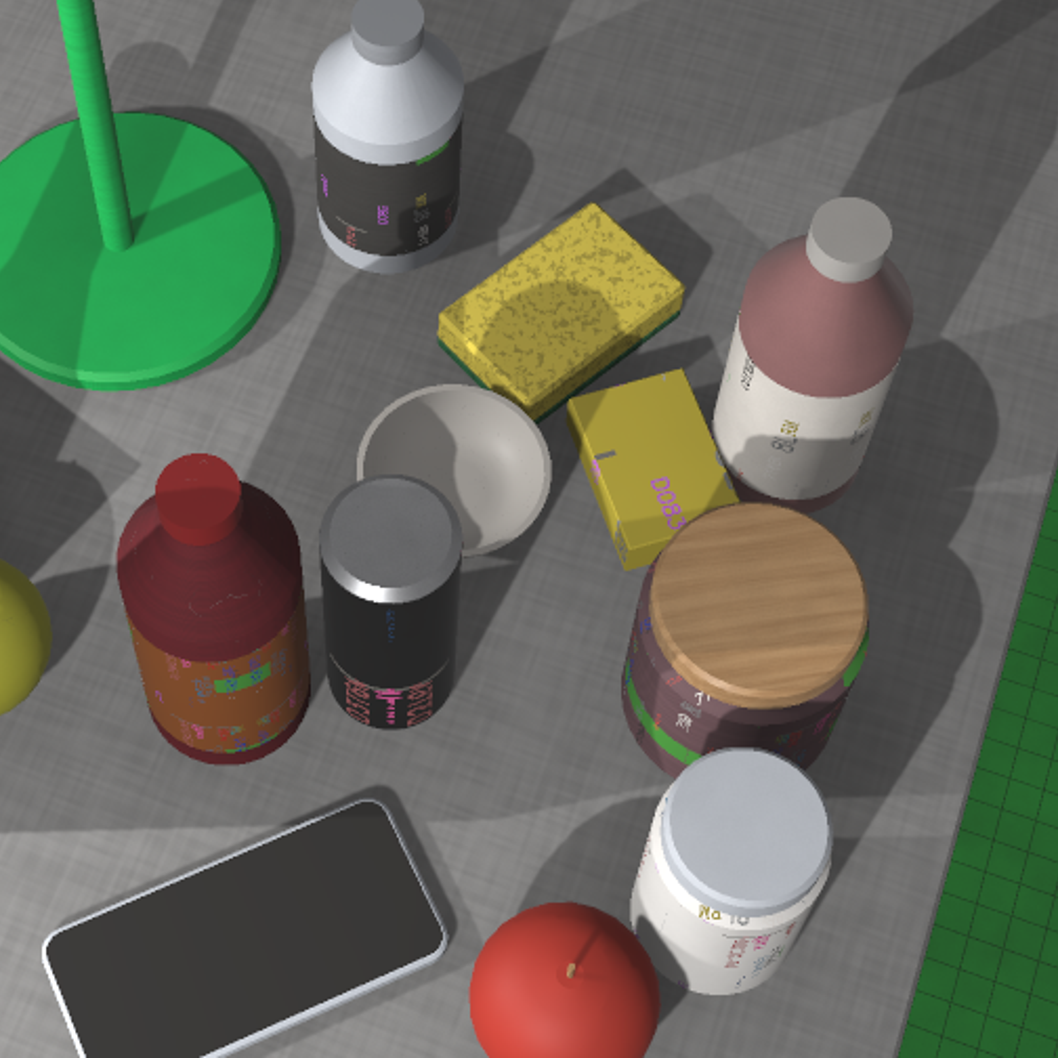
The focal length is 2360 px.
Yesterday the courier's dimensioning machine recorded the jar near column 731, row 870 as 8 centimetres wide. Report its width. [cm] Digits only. 8
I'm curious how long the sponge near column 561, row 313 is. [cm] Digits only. 13
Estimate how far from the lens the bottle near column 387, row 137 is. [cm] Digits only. 129
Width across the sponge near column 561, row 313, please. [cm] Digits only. 8
